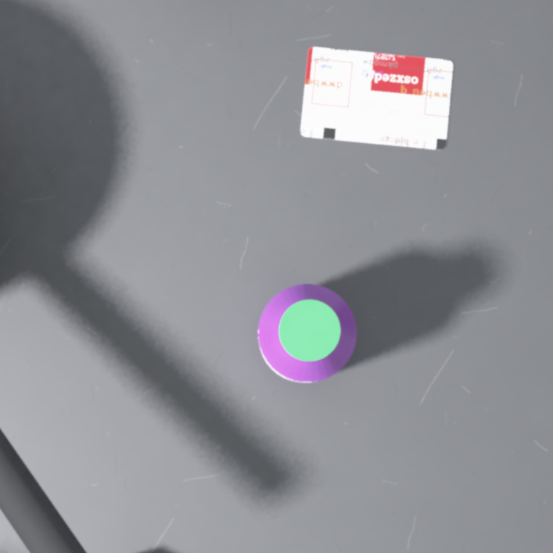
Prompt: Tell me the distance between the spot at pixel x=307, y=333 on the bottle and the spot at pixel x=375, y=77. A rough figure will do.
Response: ~19 cm

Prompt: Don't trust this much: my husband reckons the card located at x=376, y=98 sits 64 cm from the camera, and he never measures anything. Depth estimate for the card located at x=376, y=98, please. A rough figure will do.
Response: ~67 cm

